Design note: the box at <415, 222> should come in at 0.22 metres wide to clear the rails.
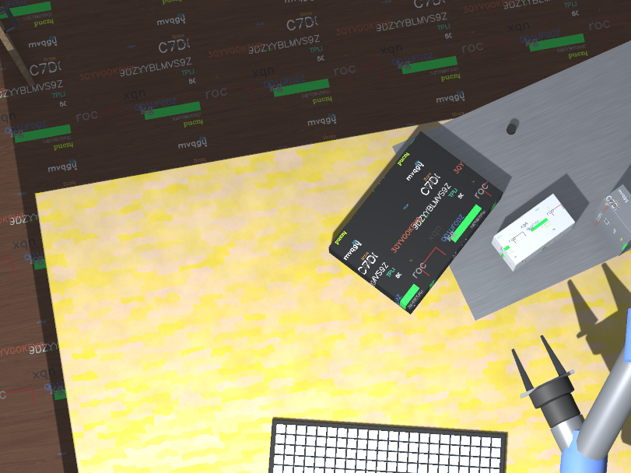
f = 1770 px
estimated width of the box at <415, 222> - 0.2 metres.
